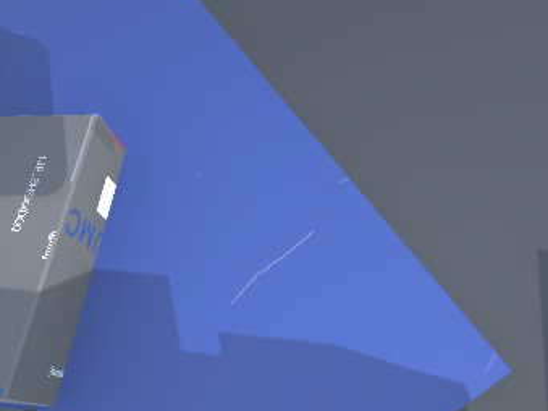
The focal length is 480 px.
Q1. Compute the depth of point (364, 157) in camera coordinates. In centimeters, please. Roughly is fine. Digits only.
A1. 16

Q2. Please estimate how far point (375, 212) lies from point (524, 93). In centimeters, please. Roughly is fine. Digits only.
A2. 7

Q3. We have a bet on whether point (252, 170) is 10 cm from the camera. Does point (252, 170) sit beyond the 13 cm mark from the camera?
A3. Yes.

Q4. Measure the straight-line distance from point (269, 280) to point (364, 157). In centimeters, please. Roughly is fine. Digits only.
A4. 5

